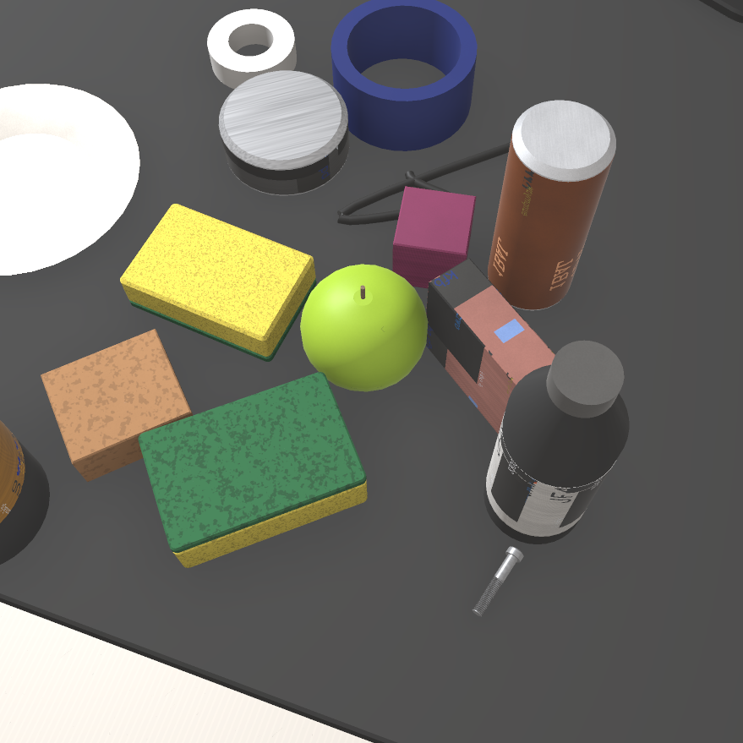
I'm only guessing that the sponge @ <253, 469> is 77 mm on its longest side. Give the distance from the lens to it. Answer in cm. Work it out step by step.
Actual size: about 10.7 cm
Opposite edges: (156, 503), (349, 434)
Size in pixels = sqrt((349 - 156)^2 + (503 - 434)^2) = 205 px
Focal length: about 910 px
Distance = focal length * actual size / size in pixels = 910 * 10.7 / 205 = 47.5 cm
